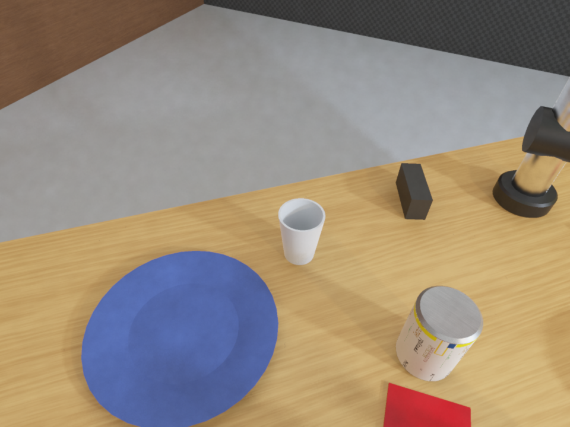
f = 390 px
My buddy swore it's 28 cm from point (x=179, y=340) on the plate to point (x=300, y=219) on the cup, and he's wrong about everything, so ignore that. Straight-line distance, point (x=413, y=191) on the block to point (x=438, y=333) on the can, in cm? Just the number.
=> 31
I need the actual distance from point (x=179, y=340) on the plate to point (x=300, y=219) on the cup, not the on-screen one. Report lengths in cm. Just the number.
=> 25
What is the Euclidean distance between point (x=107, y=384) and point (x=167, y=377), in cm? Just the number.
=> 7
